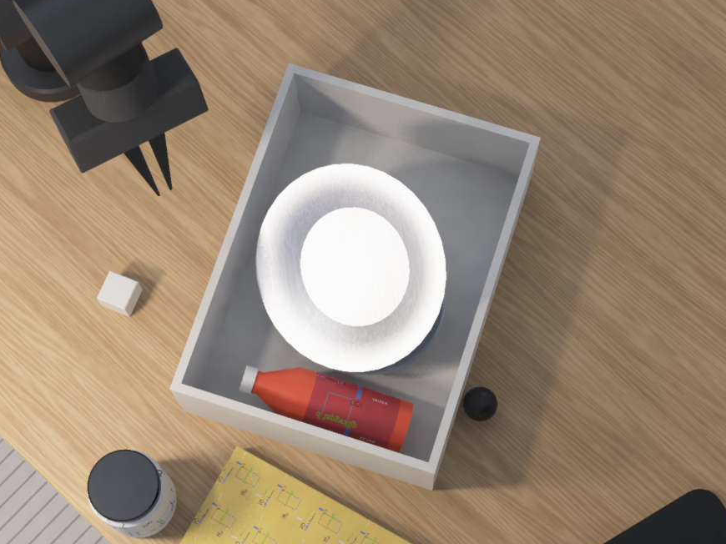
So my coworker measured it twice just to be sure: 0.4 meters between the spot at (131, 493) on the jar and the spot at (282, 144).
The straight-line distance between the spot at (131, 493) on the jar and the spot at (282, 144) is 0.4 meters.
